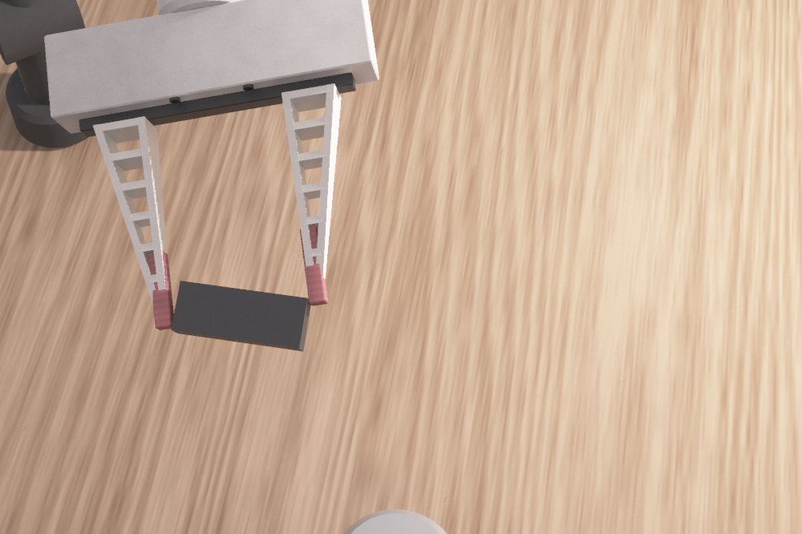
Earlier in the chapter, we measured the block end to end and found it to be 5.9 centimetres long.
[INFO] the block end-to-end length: 5.9 centimetres
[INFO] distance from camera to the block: 61.6 centimetres
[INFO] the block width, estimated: 2.3 centimetres
